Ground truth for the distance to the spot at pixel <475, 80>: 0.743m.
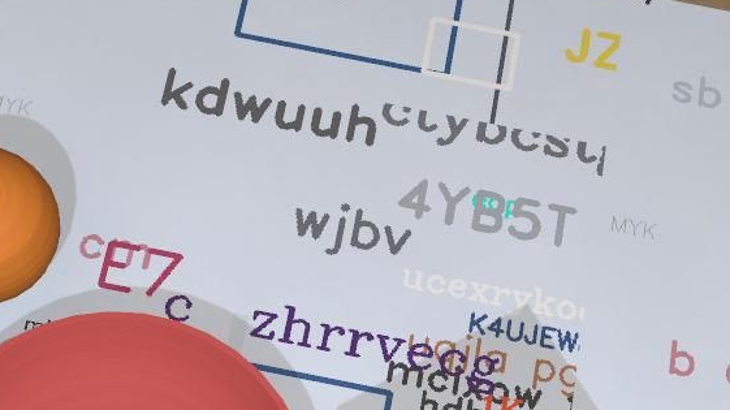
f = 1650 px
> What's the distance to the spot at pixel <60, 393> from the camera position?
0.65m
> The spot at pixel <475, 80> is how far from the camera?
0.743m
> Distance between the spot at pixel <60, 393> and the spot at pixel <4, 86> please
0.149m
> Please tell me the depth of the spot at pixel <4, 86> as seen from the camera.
0.719m
